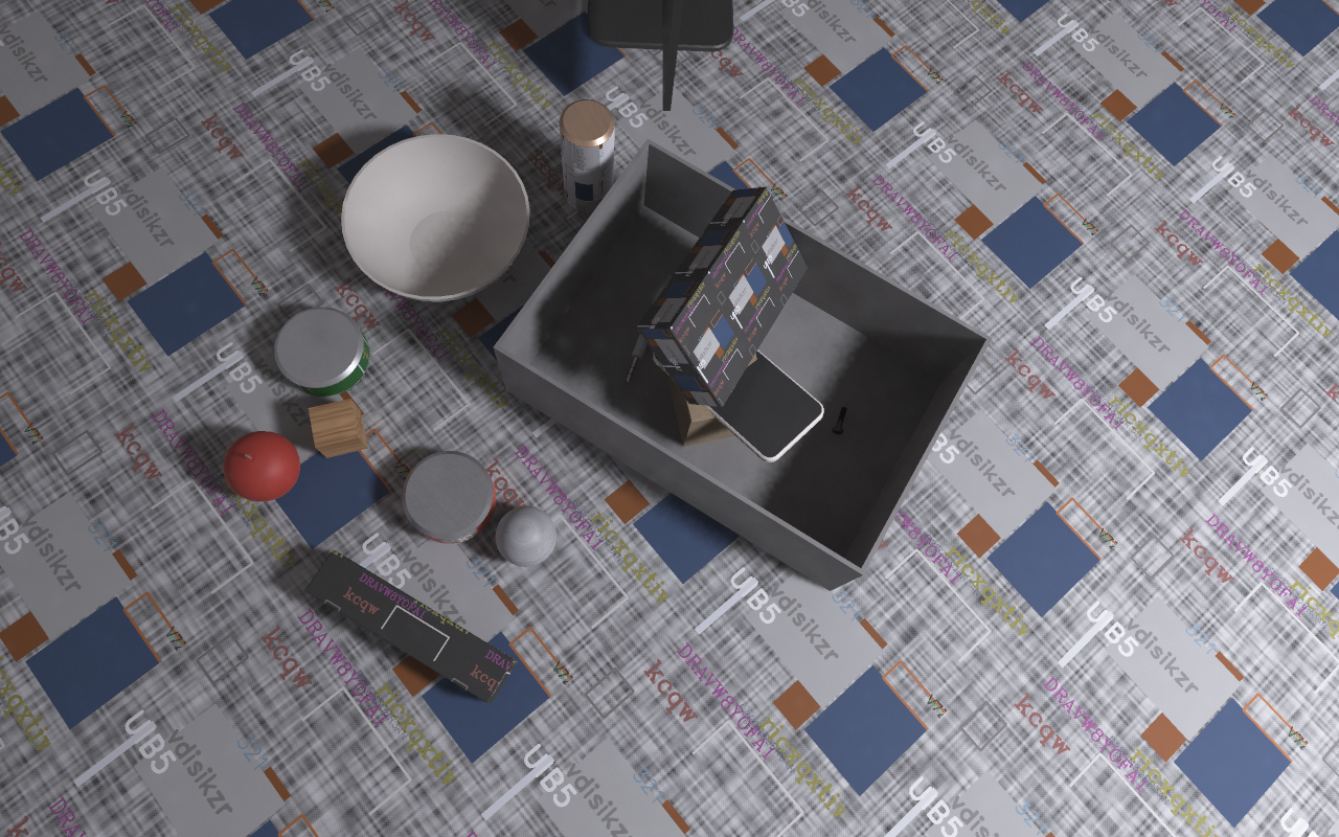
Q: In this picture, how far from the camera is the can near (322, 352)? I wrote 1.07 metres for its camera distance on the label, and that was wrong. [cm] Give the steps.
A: Actual size ≈ 9.0 cm
Opposite edges: (290, 319), (355, 383)
Size in pixels = sqrt((355 - 290)^2 + (383 - 319)^2) = 91 px
Focal length ≈ 920 px
Distance from the camera = focal length * actual size / size in pixels = 920 * 9.0 / 91 = 91.0 cm
